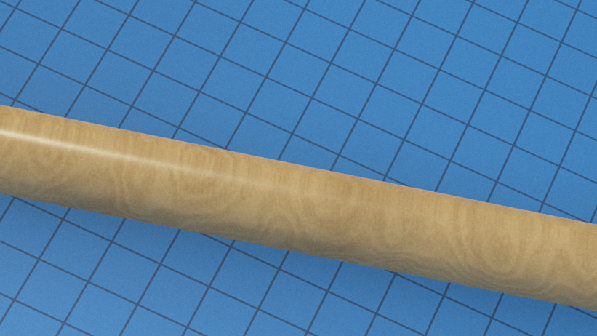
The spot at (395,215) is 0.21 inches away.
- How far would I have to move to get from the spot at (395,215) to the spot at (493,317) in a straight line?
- 1.8 inches
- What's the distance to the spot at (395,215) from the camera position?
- About 26 inches, going by the photo. Is 0.21 inches a typo?
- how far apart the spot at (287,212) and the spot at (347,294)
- 1.3 inches
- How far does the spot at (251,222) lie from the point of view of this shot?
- 25.9 inches
